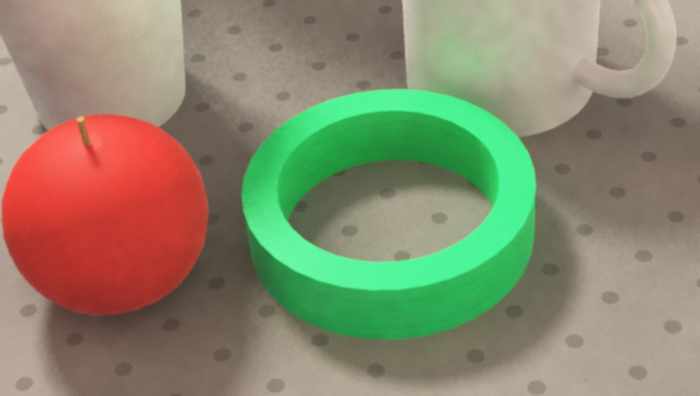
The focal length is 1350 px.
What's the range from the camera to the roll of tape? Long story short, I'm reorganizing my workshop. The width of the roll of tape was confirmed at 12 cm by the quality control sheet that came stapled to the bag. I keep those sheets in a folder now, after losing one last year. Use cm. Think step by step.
Physical size ≈ 12.0 cm (your figure)
Edge pixels: (245, 220), (534, 209)
Apparent size = sqrt((534 - 245)^2 + (220 - 209)^2) = 289 px
Depth = focal length * physical size / apparent size = 1350 * 12.0 / 289 = 56.1 cm
